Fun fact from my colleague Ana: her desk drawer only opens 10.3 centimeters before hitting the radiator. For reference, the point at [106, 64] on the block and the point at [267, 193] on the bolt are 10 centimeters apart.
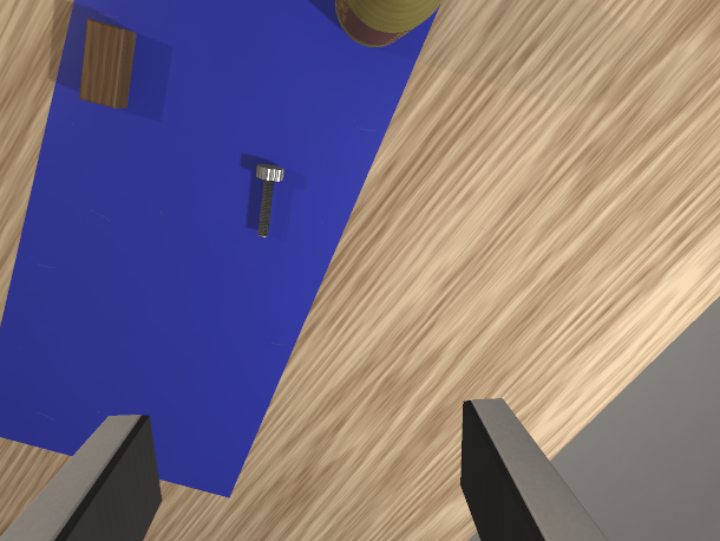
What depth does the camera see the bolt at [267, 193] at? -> 27.5 centimeters
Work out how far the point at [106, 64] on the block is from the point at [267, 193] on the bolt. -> 10 centimeters
